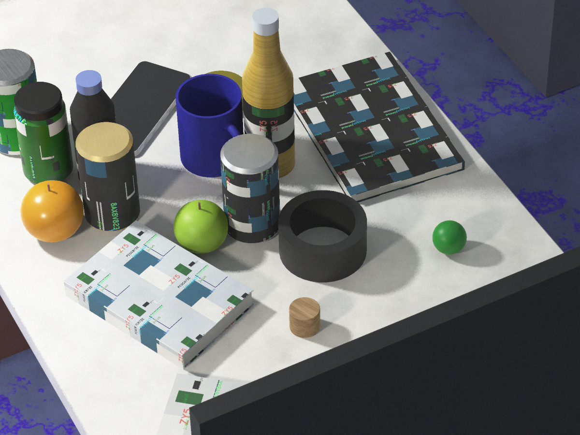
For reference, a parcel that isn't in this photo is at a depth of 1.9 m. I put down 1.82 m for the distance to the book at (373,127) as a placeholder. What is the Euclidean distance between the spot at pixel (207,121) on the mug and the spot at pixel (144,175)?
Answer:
0.12 m.
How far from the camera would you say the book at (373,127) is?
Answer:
2.5 m.
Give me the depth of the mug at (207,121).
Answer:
2.4 m.
